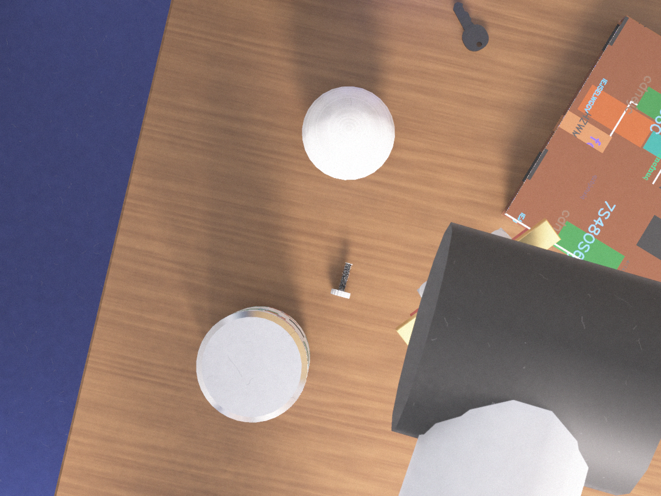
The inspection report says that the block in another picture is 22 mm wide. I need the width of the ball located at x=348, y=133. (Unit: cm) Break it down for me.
Depth ≈ 95.8 cm
Edges: (302, 133), (394, 133)
Size in pixels = 394 − 302 = 92 px
Focal length ≈ 1360 px
Real size = depth × size in pixels ÷ focal length = 95.8 × 92 ÷ 1360 = 6.5 cm
